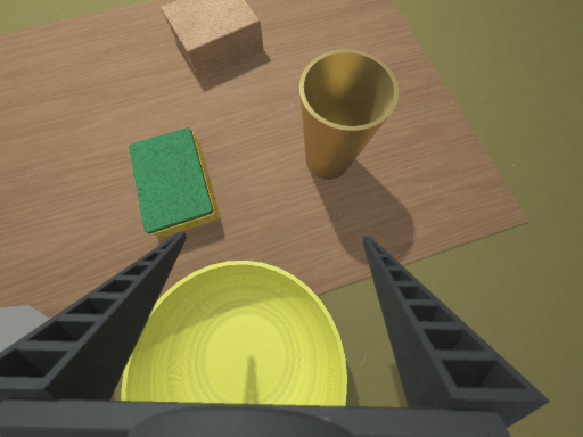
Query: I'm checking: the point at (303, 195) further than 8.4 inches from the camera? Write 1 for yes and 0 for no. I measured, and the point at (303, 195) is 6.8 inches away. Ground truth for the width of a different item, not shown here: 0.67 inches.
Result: 0.
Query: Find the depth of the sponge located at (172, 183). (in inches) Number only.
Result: 6.1
